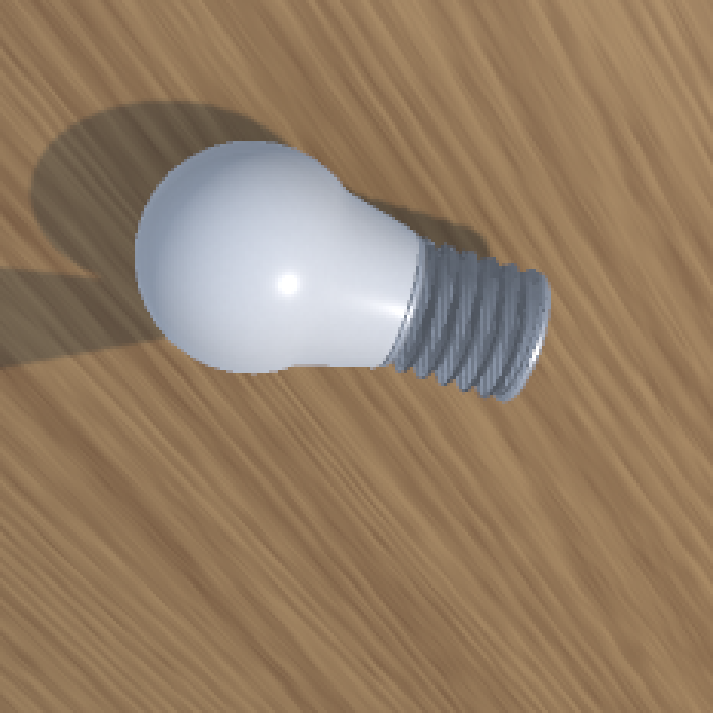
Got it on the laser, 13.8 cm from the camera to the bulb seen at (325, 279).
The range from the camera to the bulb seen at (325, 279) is 13.8 cm.
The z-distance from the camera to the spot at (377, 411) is 17.1 cm.
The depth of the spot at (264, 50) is 14.5 cm.
